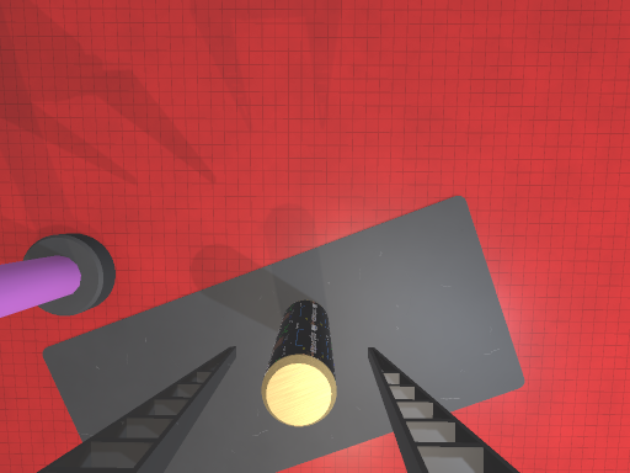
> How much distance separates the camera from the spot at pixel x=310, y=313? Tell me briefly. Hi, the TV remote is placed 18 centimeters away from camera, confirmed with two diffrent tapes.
Looks like 28.2 centimeters.
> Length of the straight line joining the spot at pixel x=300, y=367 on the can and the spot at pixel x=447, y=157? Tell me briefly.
approx 26.6 centimeters
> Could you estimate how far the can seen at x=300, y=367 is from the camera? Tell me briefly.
Estimated at 19.4 centimeters.
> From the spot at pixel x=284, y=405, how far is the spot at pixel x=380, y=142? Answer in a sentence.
My estimate is 26.8 centimeters.
